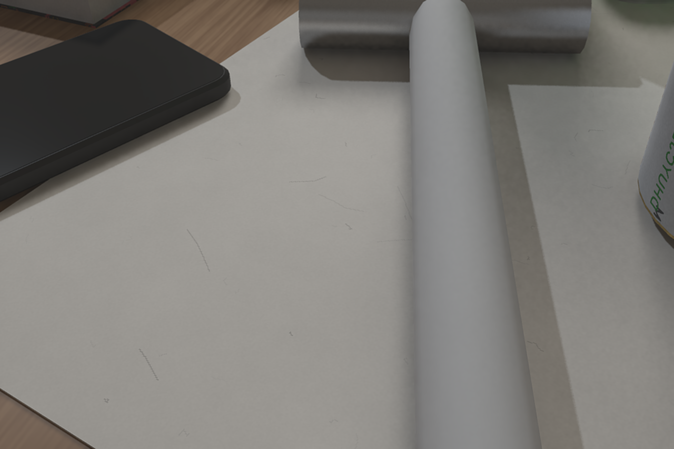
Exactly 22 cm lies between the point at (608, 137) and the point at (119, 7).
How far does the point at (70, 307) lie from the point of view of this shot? Depth: 19.9 cm.
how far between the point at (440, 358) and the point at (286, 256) 7.1 cm
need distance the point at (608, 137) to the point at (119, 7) 22 cm
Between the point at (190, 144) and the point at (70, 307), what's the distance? Straight line: 7.8 cm.
